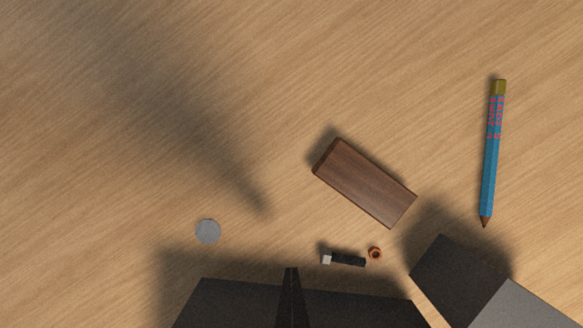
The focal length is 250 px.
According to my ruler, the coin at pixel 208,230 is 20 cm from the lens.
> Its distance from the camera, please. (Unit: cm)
20
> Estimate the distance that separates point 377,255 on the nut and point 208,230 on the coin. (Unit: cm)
14.1
